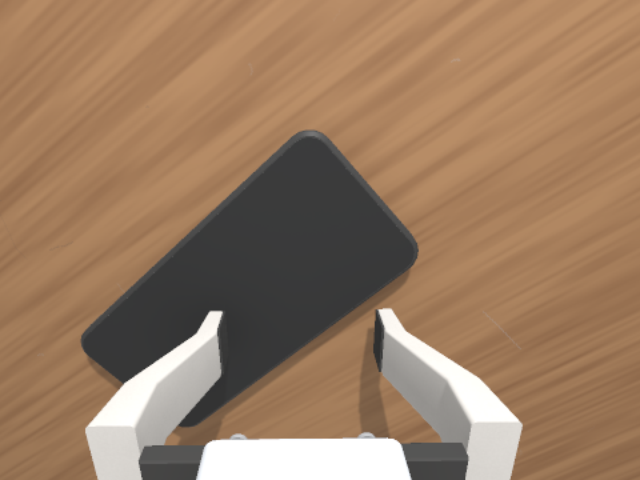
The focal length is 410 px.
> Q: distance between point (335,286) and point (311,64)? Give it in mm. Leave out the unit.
87
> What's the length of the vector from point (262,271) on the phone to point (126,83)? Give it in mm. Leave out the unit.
89
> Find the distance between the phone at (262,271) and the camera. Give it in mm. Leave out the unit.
171
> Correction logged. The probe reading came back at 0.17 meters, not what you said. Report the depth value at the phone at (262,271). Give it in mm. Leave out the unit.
170
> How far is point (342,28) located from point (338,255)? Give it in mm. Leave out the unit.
83
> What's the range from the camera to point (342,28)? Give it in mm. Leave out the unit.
146
